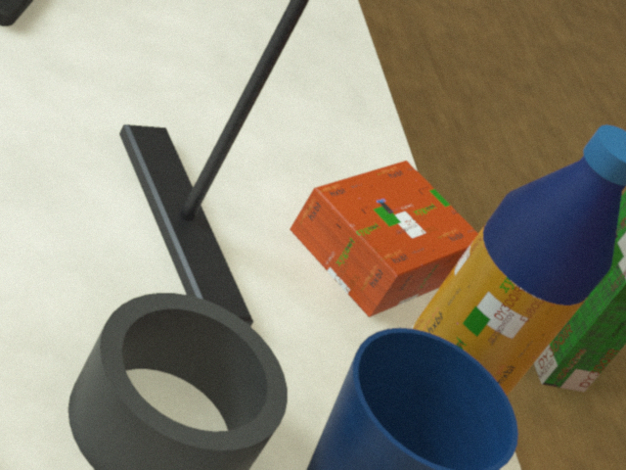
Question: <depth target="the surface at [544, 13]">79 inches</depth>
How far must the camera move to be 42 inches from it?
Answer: 37 inches

